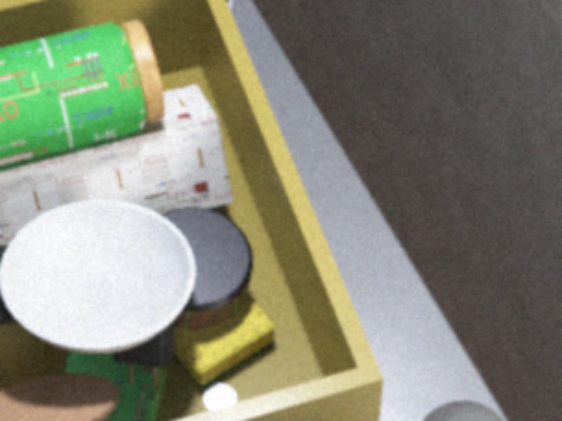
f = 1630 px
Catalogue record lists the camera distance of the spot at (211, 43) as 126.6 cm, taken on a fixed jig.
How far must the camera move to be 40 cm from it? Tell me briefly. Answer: It works out to 86.6 cm.
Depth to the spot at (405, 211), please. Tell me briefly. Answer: 203.9 cm from the camera.
